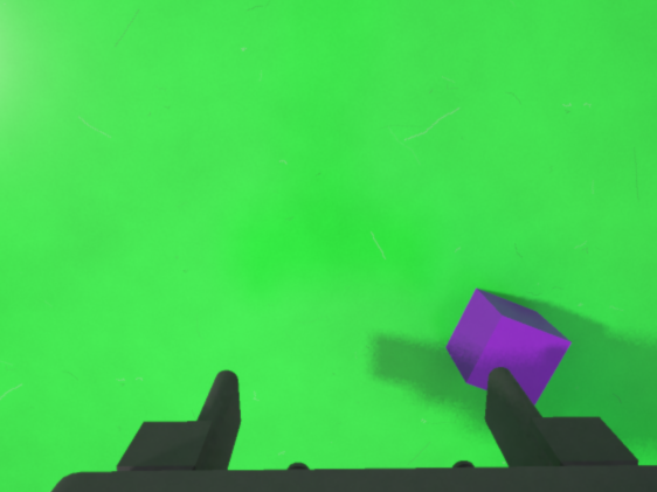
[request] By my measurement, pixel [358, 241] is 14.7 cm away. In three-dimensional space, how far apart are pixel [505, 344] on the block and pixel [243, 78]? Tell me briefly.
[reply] Straight line: 10 cm.
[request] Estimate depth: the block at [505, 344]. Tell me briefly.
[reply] That's 13.4 cm.
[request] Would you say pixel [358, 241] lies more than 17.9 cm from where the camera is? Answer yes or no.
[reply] No.
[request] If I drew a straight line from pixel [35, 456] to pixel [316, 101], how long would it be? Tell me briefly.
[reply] It comes to 14.5 cm.
